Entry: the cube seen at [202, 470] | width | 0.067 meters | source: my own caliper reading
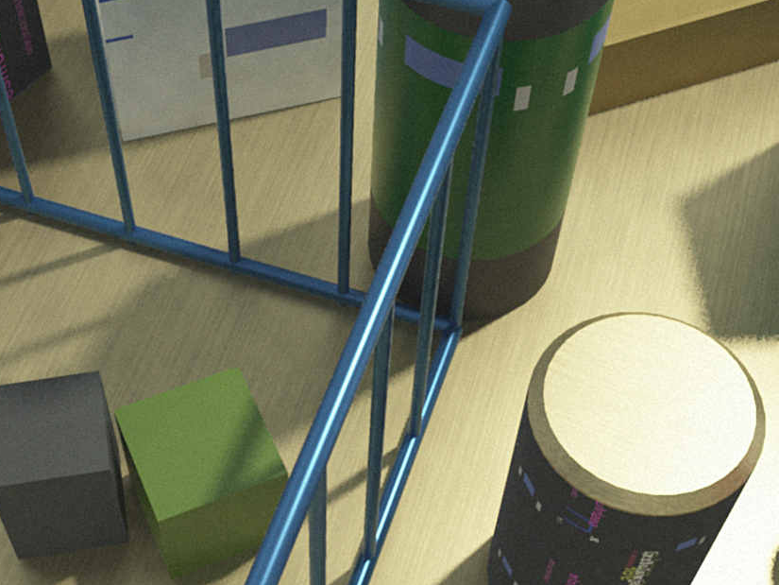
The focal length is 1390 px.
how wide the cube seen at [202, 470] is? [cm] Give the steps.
True size ≈ 6.7 cm, as given
There's nothing to calculate: the width is 6.7 cm.
